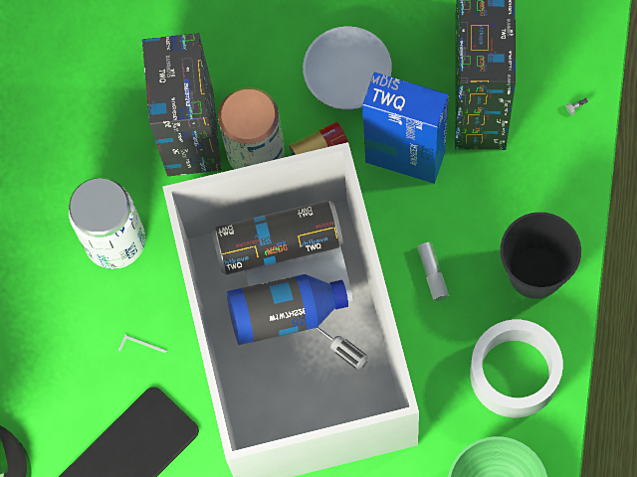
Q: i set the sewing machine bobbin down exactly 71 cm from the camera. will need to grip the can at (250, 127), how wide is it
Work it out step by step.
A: Distance ≈ 218.3 cm
Edge pixels: (221, 132), (279, 119)
Apparent size = √((279 − 221)² + (132 − 119)²) = 59 px
Focal length ≈ 2020 px
True size = distance × apparent size ÷ focal length = 218.3 × 59 ÷ 2020 = 6.4 cm
